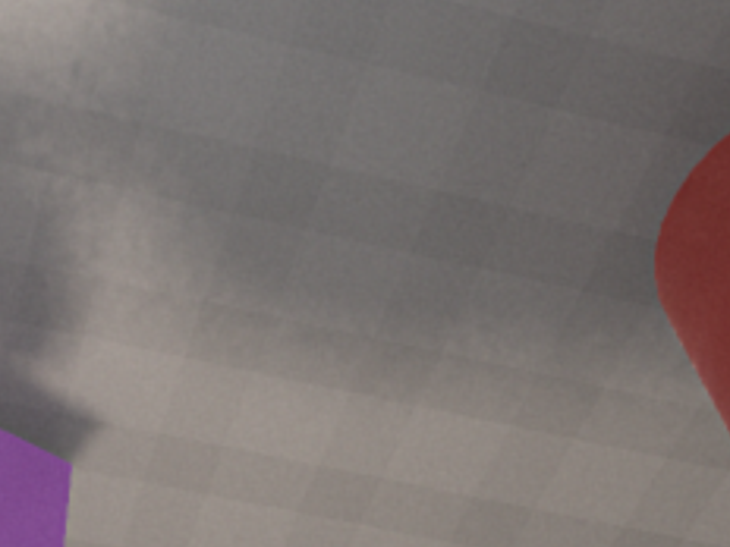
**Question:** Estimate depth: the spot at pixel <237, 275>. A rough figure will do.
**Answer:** 0.14 m

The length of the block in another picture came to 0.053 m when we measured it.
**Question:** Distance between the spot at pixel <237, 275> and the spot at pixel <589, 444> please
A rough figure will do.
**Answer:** 0.05 m

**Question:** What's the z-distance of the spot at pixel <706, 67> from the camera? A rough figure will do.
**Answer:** 0.13 m

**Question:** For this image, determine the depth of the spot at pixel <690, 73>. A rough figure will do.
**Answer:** 0.13 m

